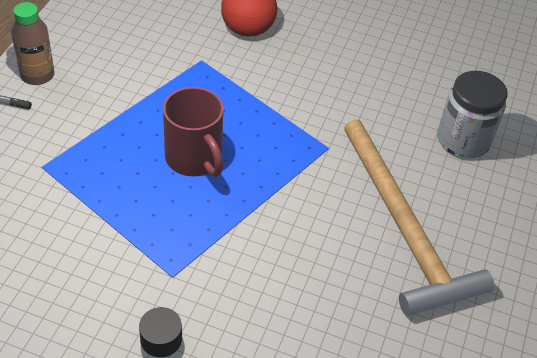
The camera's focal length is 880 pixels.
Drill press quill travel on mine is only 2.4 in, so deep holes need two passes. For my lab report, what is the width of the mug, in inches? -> 3 in
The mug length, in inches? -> 4 in
